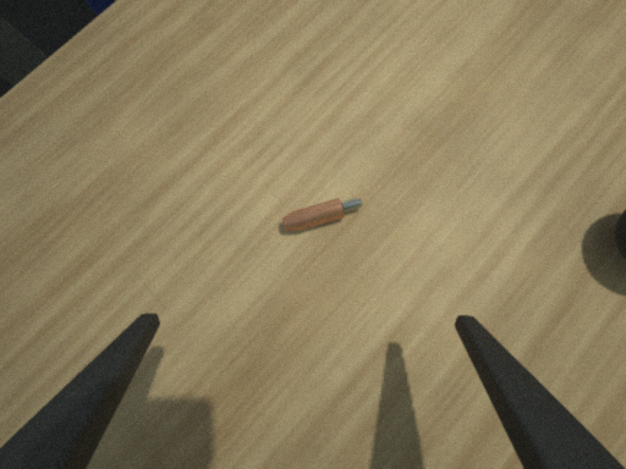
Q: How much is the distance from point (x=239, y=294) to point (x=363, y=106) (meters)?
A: 0.131 meters.
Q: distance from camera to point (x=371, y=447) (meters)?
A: 0.143 meters.
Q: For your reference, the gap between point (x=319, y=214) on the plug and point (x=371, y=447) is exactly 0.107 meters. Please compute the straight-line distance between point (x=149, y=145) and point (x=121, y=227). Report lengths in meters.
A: 0.052 meters.
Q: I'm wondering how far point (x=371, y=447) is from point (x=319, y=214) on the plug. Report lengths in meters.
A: 0.107 meters.
